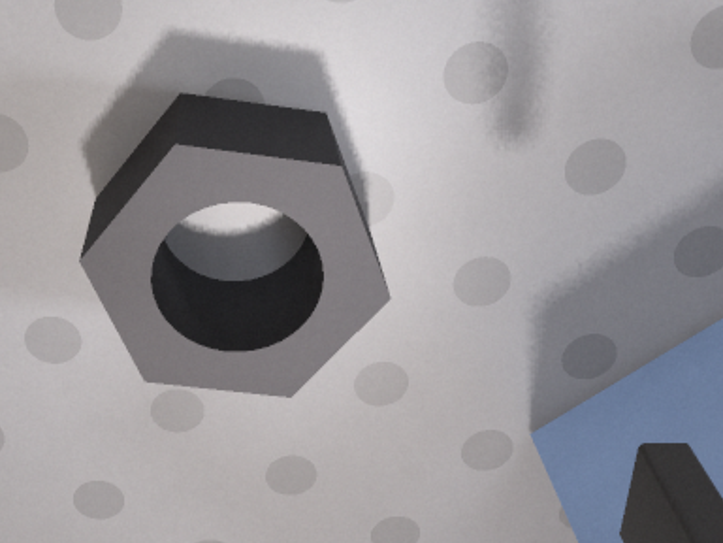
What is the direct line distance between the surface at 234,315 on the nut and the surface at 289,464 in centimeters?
Roughly 4.2 cm.
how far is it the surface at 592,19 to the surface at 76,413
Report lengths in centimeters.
It's about 10.7 cm.
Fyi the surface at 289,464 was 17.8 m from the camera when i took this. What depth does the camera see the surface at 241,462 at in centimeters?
Roughly 17.7 cm.
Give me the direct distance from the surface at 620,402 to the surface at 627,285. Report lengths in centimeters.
Roughly 2.1 cm.
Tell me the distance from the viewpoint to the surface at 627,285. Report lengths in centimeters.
Roughly 16.8 cm from the viewpoint.
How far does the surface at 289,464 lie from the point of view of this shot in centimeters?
Roughly 17.8 cm. The 17.8 m figure must have the wrong number or unit.
